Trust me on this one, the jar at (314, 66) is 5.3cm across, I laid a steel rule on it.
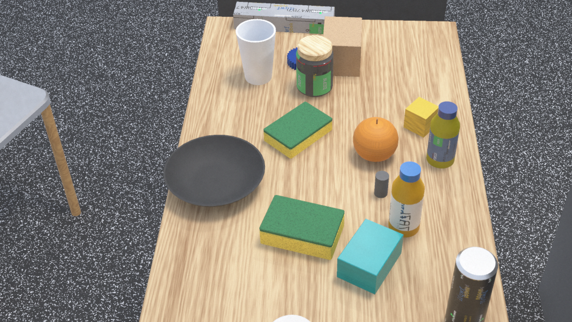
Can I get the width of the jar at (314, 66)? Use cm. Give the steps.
True size ≈ 5.3 cm, as given
No estimate is needed, so the answer is 5.3 cm.
